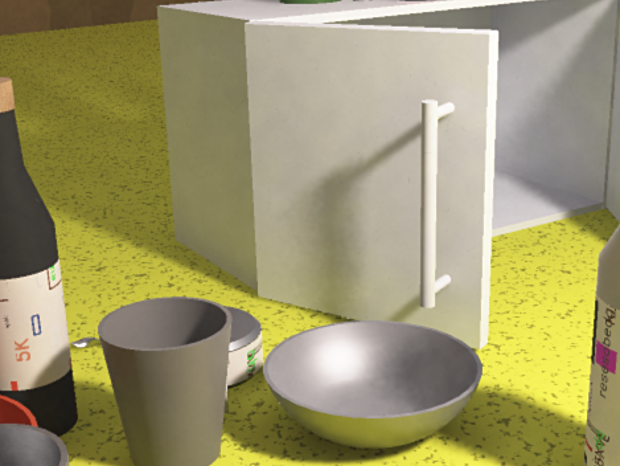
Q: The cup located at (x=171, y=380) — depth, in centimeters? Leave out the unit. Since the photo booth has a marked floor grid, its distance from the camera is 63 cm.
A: 63
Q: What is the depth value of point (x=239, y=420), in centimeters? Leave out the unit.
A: 74
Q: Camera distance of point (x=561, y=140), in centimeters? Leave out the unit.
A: 125
